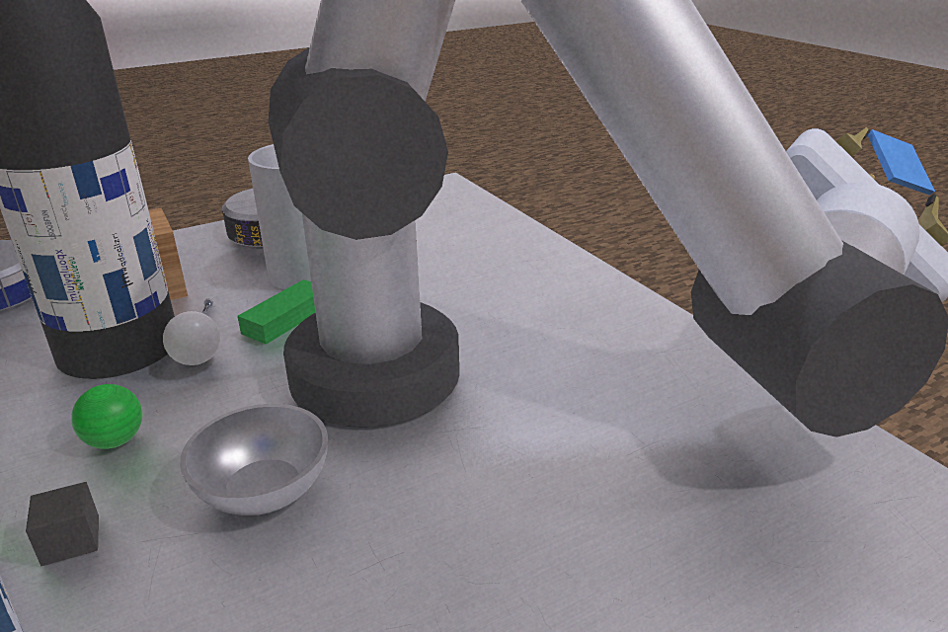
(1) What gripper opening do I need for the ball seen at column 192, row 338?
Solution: 3.8cm
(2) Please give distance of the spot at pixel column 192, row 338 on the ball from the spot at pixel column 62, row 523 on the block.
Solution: 17.1cm
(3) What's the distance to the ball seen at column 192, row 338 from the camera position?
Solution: 52.9cm
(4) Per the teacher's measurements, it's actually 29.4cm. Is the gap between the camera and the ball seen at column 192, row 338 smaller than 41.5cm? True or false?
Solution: True
